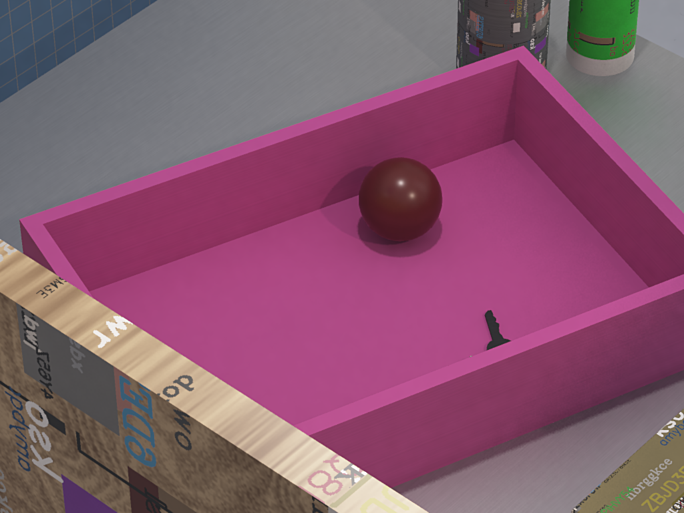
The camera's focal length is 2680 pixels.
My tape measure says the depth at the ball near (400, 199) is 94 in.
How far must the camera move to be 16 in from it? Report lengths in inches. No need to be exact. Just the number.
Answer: 78
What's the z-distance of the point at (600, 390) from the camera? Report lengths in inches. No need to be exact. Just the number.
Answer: 90
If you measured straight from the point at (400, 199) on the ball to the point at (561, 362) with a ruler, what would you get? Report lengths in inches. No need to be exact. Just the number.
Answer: 10
